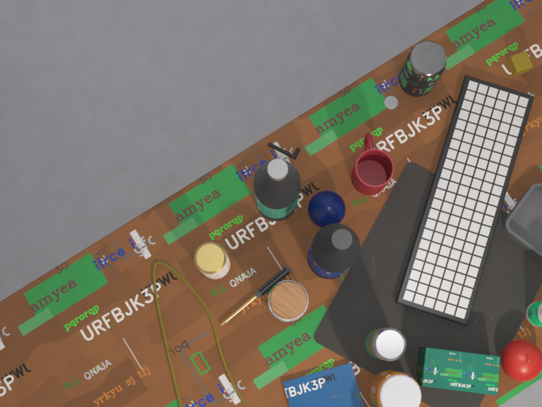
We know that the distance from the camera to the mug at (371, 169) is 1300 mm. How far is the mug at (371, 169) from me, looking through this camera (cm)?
130 centimeters

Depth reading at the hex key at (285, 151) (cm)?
130 centimeters

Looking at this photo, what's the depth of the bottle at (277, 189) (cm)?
111 centimeters

